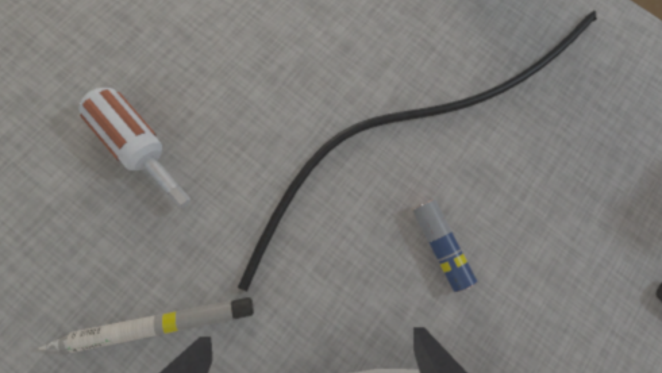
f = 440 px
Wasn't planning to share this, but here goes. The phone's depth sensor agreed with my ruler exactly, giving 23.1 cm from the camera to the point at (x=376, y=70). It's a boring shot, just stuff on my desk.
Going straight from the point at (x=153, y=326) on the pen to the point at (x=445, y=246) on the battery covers 13.2 cm.
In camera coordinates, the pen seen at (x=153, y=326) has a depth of 18.9 cm.
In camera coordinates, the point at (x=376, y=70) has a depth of 23.1 cm.
